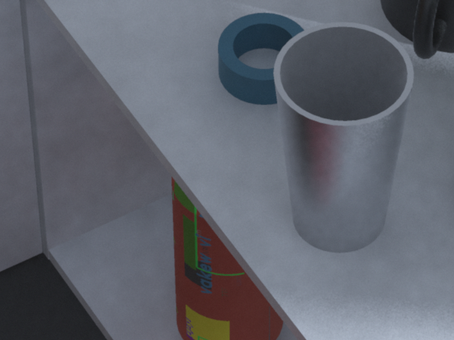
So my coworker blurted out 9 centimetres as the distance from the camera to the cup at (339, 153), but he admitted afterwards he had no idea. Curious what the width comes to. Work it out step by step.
Depth ≈ 138.8 cm
Opposite edges: (283, 144), (403, 129)
Apparent size = √((403 − 283)² + (144 − 129)²) = 121 px
Focal length ≈ 2930 px
Real size = depth × apparent size / focal length = 138.8 × 121 / 2930 = 5.7 cm
